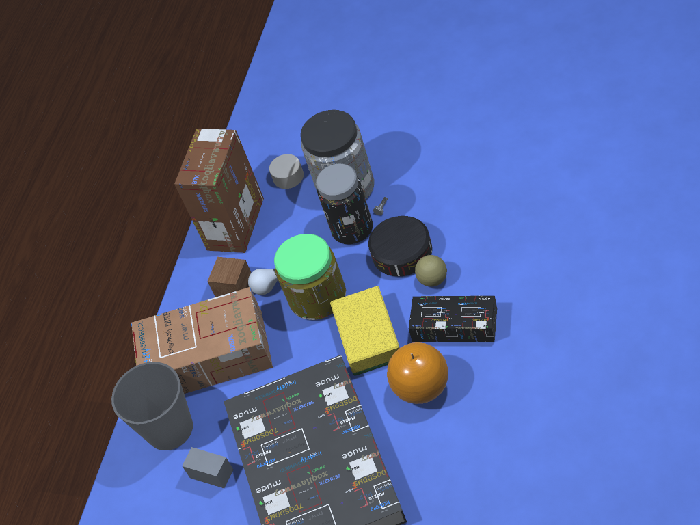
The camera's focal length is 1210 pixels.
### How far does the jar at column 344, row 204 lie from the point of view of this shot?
1.63 metres

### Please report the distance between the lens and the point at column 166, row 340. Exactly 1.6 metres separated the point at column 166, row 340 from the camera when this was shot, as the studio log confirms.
1.6 metres

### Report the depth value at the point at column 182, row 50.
3.19 metres

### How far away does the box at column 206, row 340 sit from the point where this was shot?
1.59 metres

